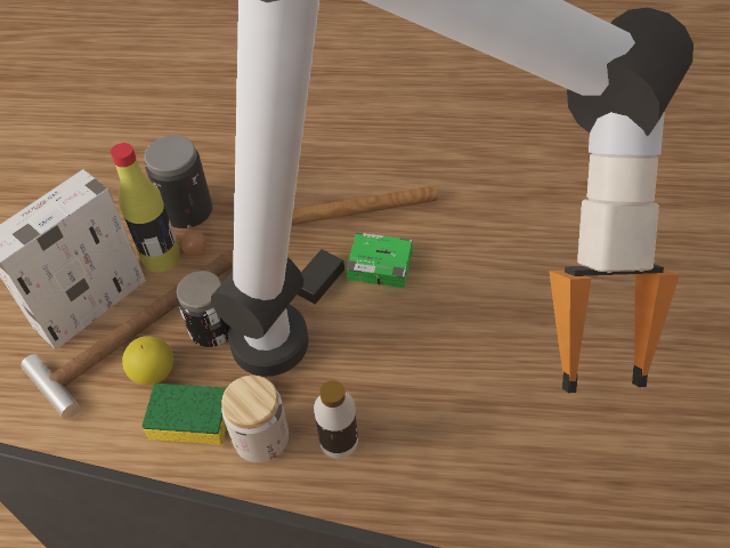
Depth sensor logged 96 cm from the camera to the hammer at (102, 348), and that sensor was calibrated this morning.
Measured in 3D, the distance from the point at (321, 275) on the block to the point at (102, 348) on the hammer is 27.4 cm.
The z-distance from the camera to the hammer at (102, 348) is 96 cm.
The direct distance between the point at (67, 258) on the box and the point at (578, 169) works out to 68 cm.
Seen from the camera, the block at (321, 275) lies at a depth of 101.2 cm.
